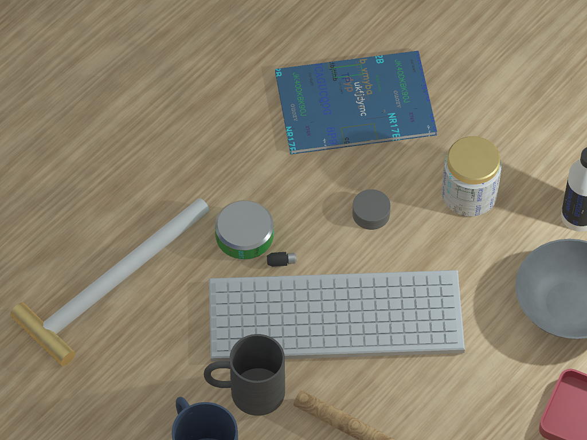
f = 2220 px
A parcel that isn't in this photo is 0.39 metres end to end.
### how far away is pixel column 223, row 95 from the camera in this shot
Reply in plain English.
That's 3.38 metres.

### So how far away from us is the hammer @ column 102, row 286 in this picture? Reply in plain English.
That's 3.17 metres.

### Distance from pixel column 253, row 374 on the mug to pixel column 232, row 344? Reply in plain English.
They're about 0.05 metres apart.

